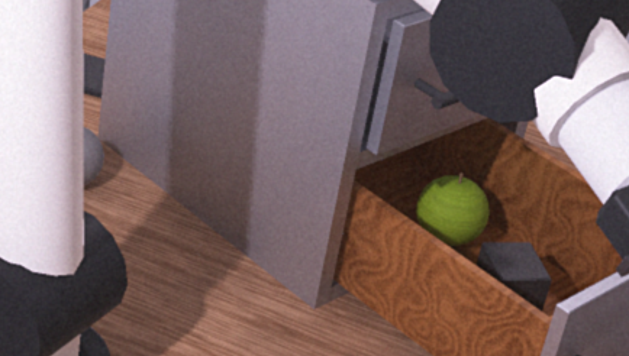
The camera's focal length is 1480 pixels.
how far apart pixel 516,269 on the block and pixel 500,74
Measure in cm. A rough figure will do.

Approx. 43 cm

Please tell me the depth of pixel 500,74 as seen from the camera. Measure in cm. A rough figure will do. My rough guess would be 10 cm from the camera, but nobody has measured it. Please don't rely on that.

Approx. 87 cm

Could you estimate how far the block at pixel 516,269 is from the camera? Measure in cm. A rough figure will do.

Approx. 127 cm

